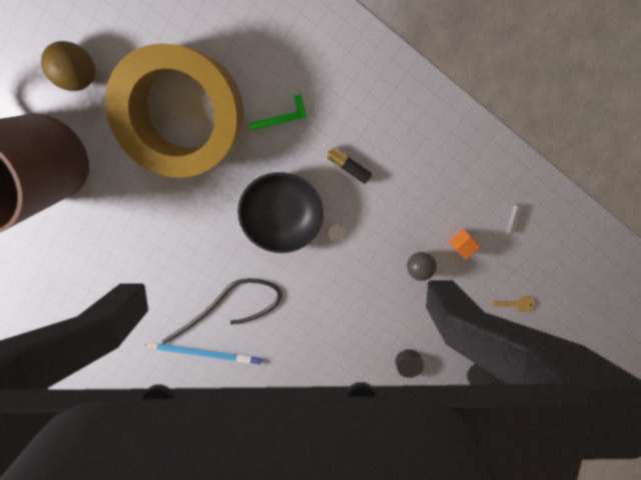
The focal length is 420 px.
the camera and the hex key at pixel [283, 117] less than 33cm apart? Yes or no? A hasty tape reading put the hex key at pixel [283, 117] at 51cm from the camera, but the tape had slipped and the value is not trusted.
no
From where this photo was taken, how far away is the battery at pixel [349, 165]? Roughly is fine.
43cm
